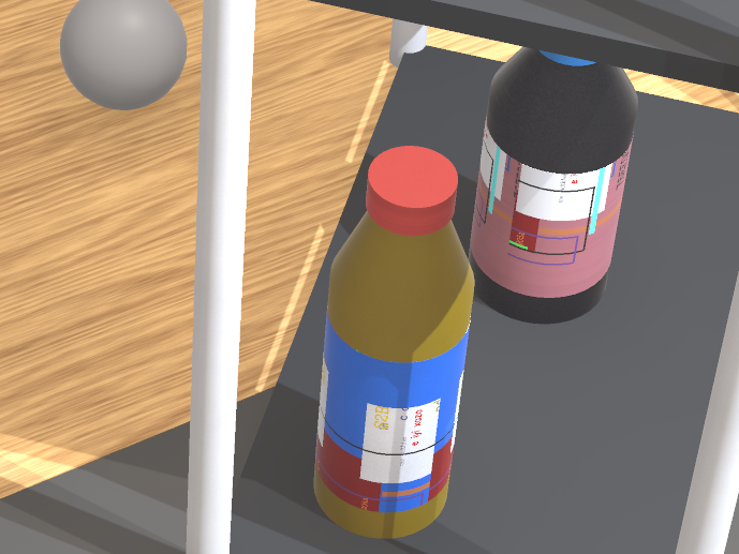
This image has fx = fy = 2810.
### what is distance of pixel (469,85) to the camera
~1205 millimetres

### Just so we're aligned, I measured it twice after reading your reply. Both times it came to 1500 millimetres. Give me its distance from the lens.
1500 millimetres

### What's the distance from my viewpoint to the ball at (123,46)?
~1438 millimetres

